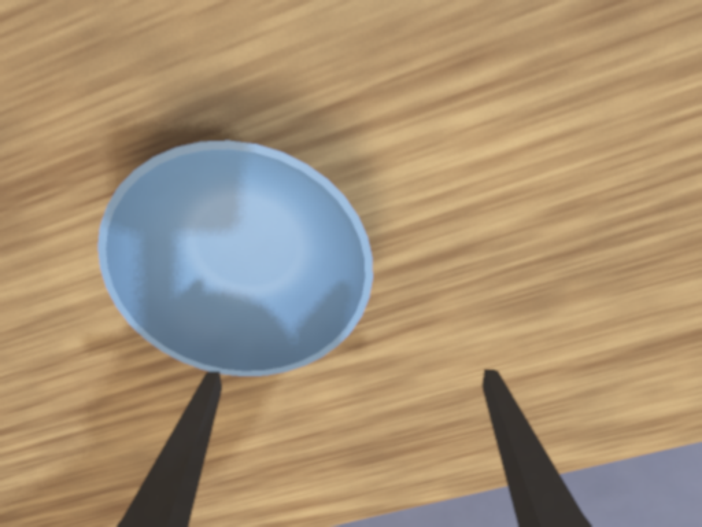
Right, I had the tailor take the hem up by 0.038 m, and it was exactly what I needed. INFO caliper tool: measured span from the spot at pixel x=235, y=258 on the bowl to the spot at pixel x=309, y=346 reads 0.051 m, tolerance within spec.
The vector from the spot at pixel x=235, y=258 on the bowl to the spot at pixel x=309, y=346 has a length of 0.051 m.
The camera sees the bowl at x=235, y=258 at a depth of 0.248 m.
